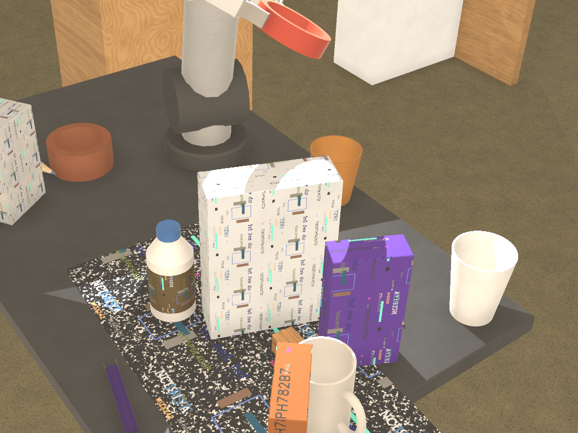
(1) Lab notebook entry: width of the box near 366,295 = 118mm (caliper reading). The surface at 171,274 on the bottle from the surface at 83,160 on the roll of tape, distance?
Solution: 427mm
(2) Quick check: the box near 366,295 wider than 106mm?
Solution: Yes
